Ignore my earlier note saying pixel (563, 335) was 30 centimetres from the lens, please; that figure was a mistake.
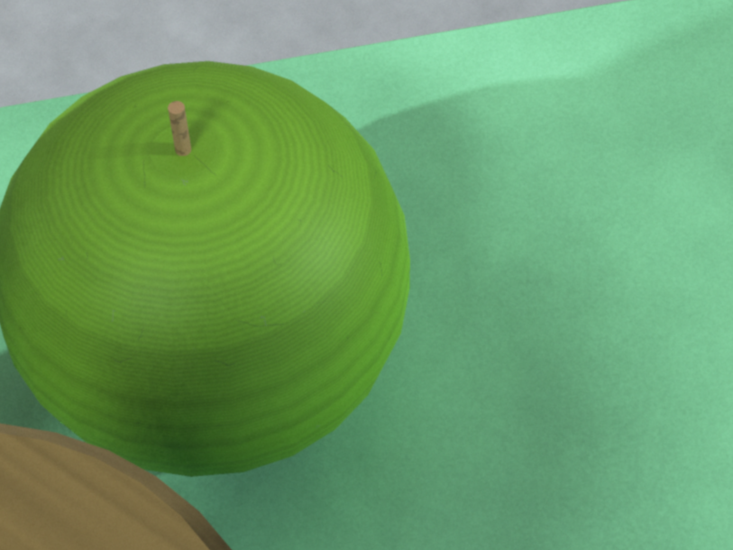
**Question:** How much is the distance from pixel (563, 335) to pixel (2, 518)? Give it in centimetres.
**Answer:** roughly 17.7 centimetres

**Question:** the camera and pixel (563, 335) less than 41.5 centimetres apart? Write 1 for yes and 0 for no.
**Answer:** 1

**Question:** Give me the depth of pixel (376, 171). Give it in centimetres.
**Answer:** roughly 27.6 centimetres

